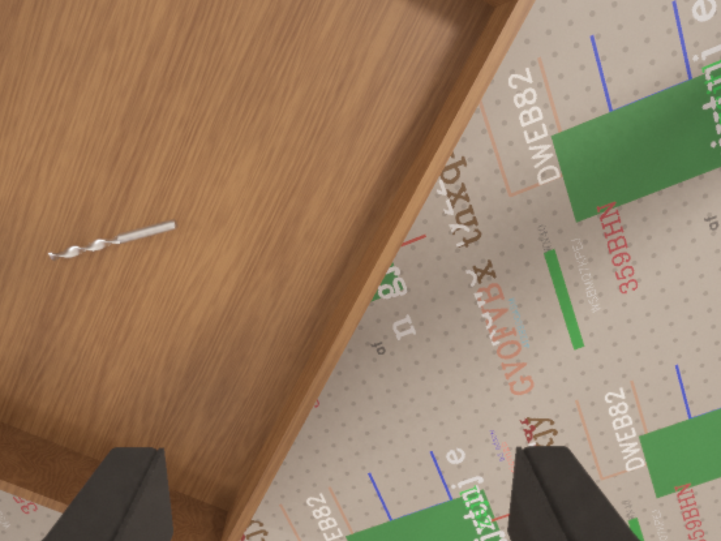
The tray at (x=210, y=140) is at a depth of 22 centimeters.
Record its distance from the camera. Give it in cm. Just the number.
22

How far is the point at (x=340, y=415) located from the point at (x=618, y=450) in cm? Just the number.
12.3

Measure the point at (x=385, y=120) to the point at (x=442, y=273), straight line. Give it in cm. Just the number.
6.3

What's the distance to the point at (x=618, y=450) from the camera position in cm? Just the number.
26.9

